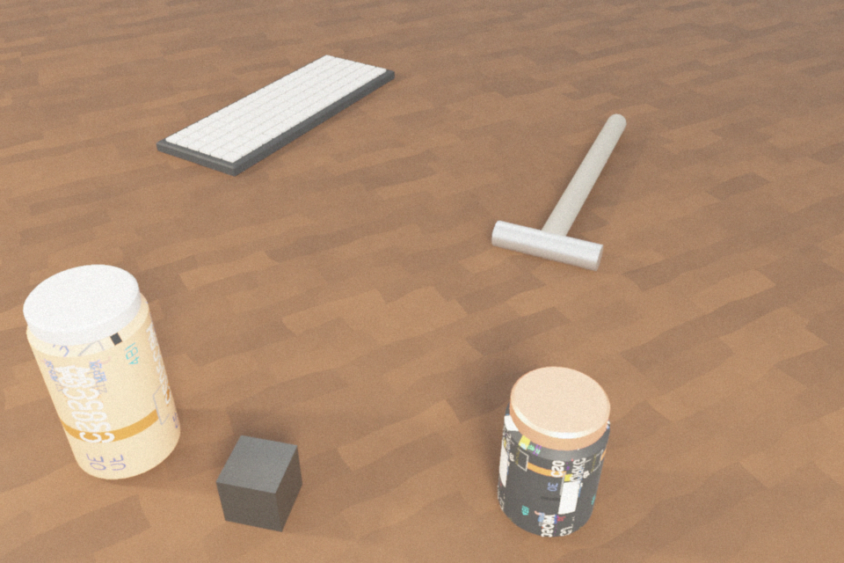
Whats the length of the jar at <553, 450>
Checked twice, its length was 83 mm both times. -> 83 mm
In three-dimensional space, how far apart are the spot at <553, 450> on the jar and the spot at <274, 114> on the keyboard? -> 508 mm
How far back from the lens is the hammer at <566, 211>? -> 595 mm
